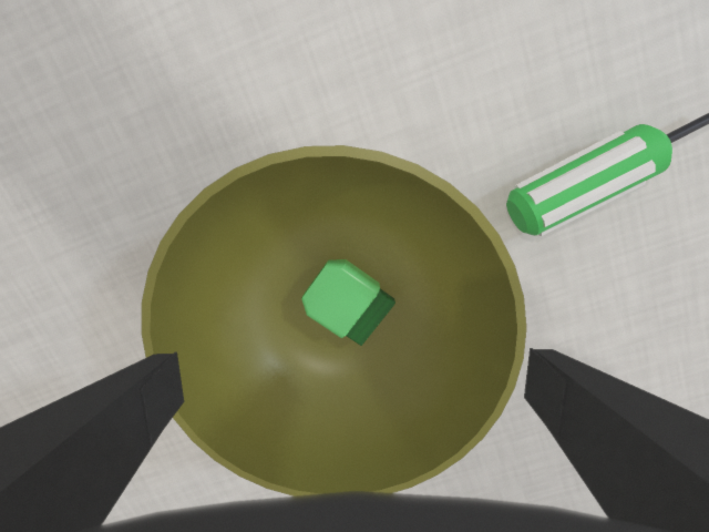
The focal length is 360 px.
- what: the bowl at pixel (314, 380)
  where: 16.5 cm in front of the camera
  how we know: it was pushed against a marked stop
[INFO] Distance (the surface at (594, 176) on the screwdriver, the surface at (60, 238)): 22.1 cm
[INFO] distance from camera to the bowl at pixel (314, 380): 16.5 cm
